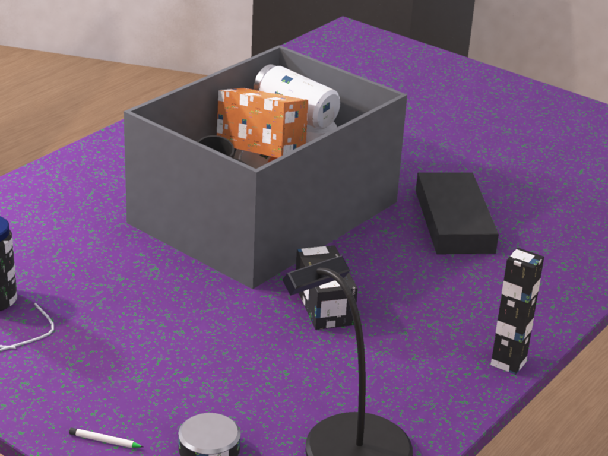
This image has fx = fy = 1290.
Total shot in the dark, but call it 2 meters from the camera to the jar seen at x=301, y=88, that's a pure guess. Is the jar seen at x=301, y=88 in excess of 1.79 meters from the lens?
yep
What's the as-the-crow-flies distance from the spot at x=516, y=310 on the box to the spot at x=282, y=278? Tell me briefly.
Looks like 0.43 meters.
